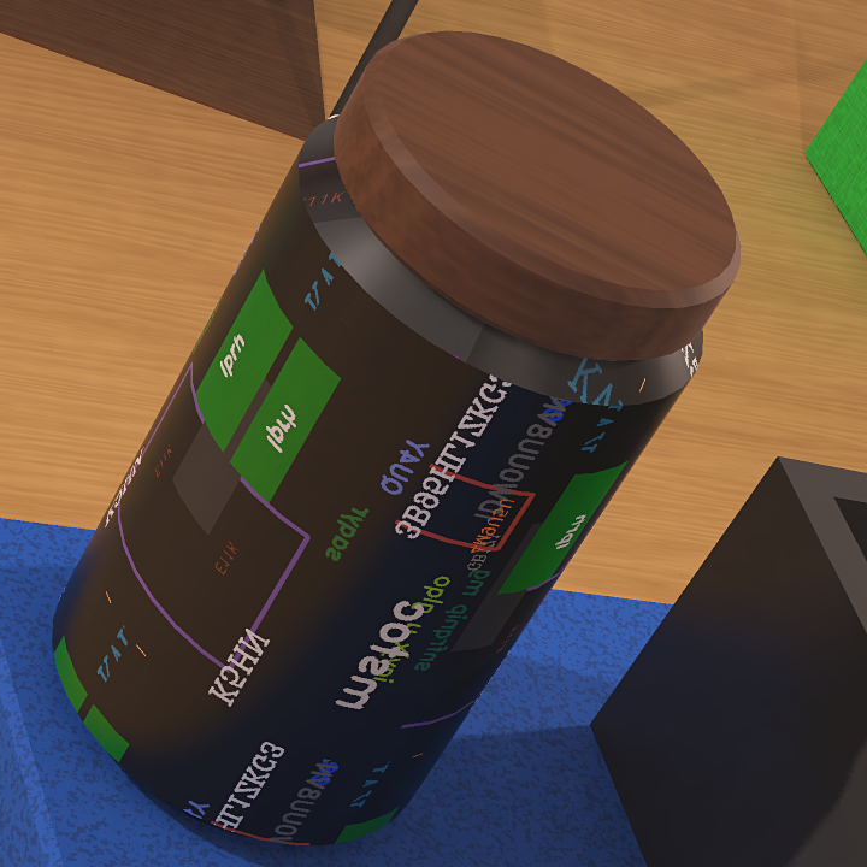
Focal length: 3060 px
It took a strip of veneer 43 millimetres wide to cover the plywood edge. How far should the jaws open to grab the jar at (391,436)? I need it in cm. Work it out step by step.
Depth ~ 51.1 cm
Endpoints: (206, 324), (568, 563)
Size in the image = sqrt((568 - 206)**2 + (563 - 324)**2) = 434 px
True size = depth * size in the image / focal length = 51.1 * 434 / 3060 = 7.2 cm
